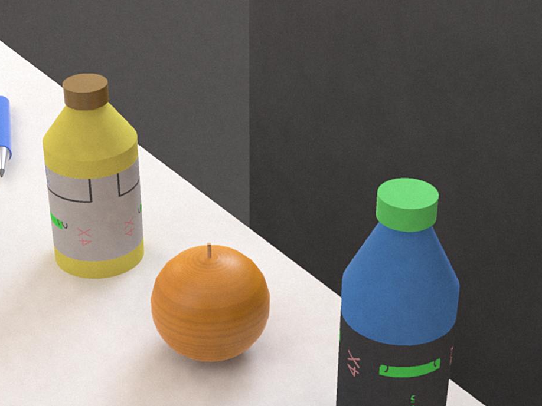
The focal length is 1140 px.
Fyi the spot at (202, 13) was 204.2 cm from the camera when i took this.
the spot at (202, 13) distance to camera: 204.2 cm.
